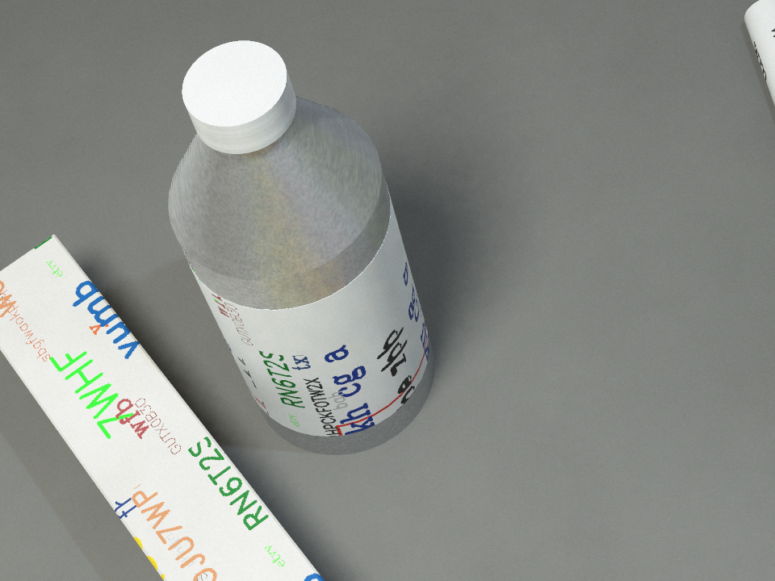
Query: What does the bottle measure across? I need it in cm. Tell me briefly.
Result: The bottle: about 6 cm.
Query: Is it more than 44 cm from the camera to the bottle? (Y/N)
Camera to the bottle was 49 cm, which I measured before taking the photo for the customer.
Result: Y
